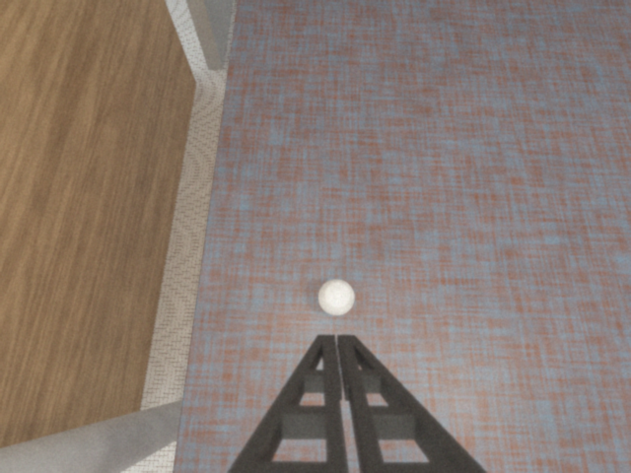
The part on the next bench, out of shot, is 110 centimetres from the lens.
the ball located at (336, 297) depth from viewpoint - 37.5 centimetres
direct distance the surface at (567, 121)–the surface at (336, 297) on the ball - 43 centimetres
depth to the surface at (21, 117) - 58.5 centimetres
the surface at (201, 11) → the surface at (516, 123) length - 116.8 centimetres
